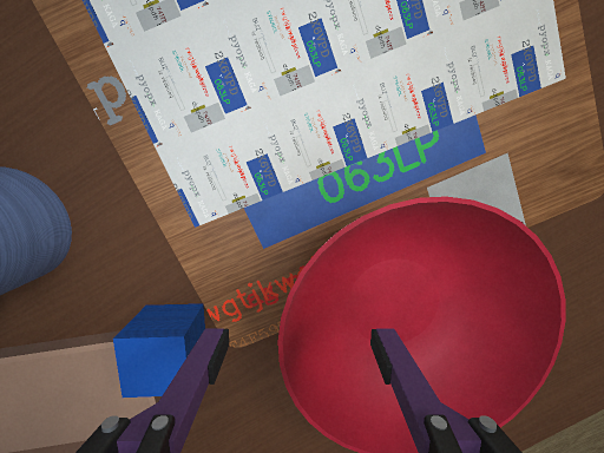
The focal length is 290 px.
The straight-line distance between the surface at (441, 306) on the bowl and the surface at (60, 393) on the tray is 33 centimeters.
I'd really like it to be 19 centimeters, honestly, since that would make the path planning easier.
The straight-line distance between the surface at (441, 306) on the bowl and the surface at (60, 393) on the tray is 33 centimeters.
